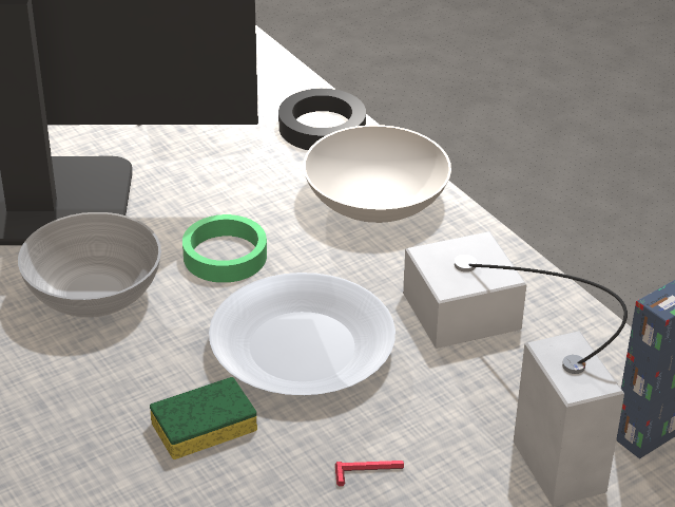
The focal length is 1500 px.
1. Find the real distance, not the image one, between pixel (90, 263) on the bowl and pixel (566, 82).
180 cm or so.
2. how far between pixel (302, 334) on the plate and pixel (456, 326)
Roughly 16 cm in a straight line.
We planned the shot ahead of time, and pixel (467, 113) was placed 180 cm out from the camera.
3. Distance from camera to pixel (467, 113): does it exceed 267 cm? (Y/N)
N
